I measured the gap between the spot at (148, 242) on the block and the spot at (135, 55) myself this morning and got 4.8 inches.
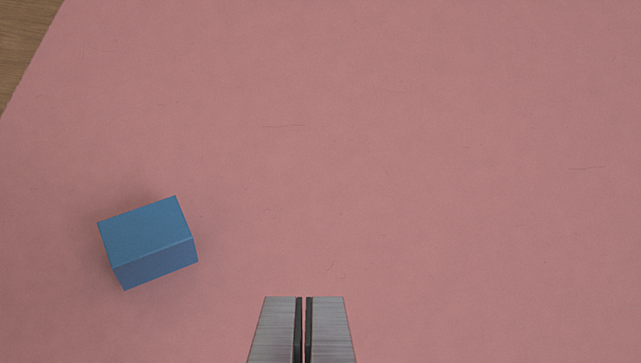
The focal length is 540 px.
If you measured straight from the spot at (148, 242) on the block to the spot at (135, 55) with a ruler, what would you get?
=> 4.8 inches
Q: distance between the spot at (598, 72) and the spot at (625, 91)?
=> 0.7 inches
